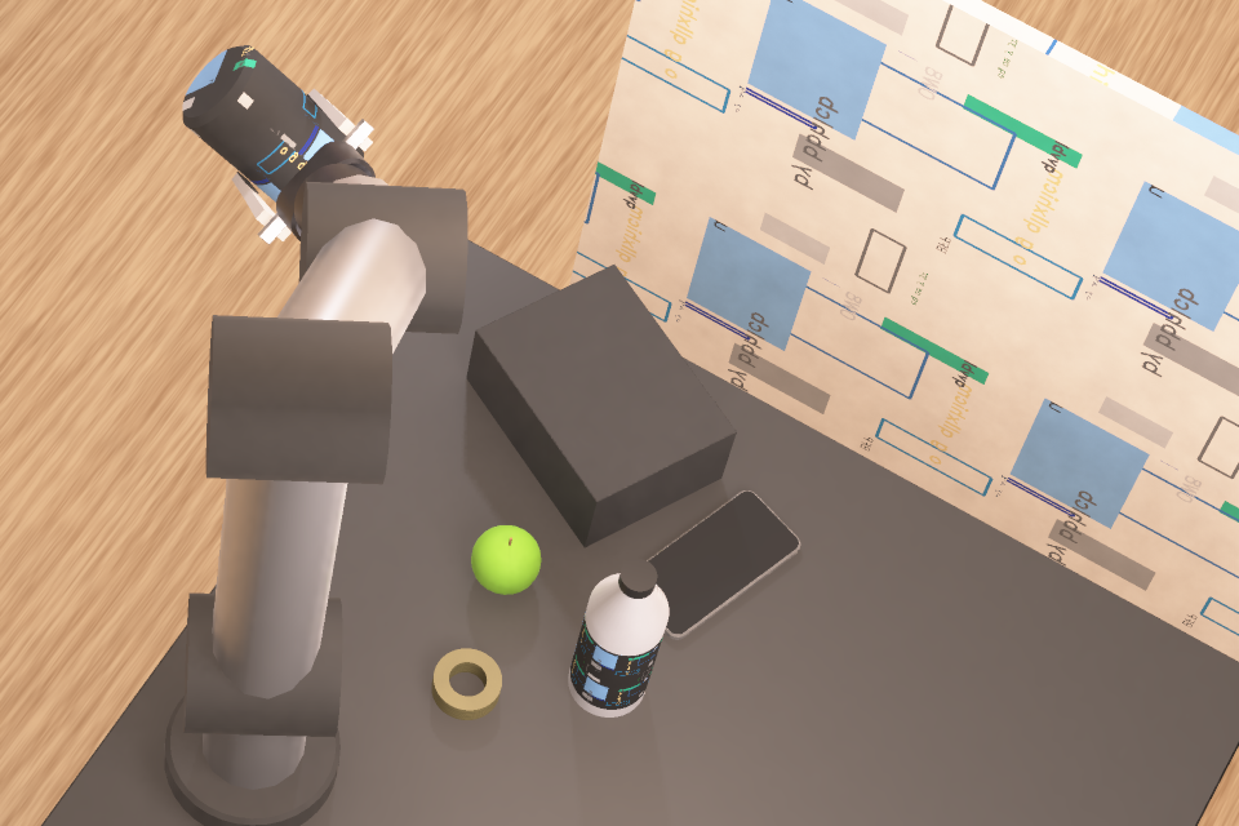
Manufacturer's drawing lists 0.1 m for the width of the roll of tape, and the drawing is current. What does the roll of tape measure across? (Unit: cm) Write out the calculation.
Real size ≈ 10.0 cm (as stated)
No estimate is needed, so the answer is 10.0 cm.
